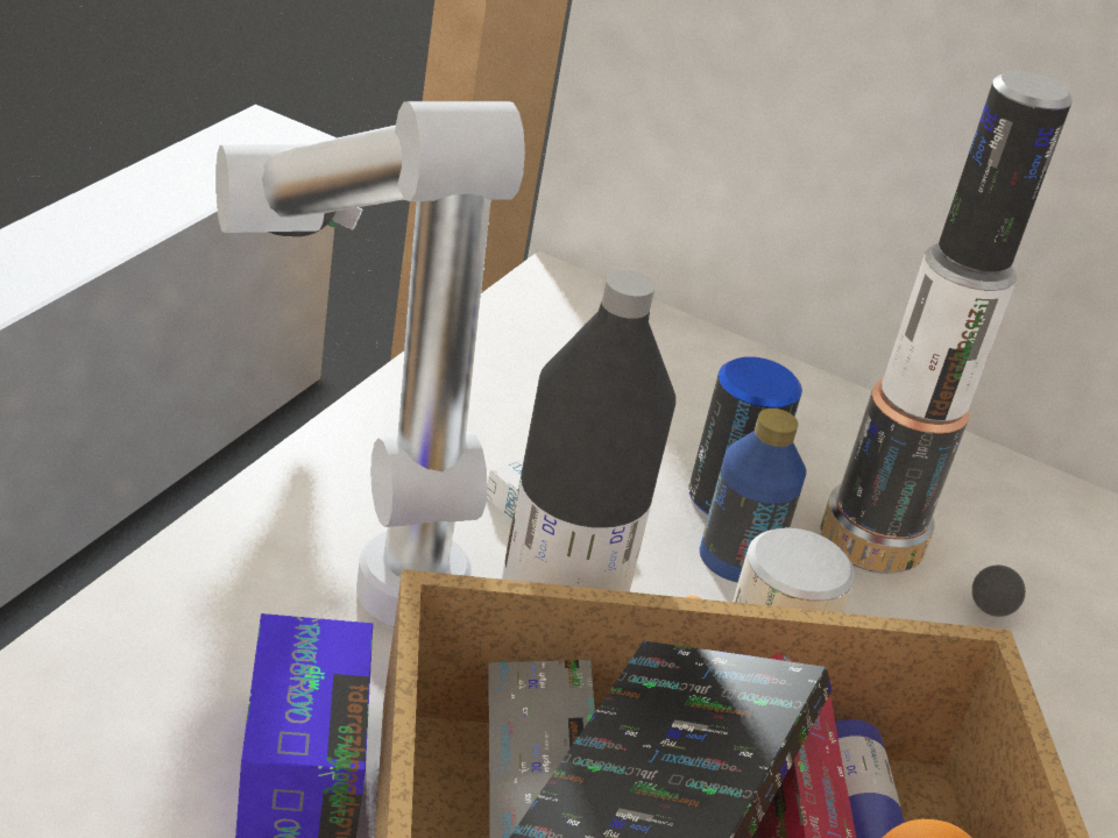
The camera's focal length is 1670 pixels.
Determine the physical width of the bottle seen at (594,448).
8.5cm or so.

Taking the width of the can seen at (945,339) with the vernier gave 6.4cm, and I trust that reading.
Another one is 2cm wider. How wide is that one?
That comes to 8.4cm.

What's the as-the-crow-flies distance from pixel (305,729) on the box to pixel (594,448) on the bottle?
24.4cm

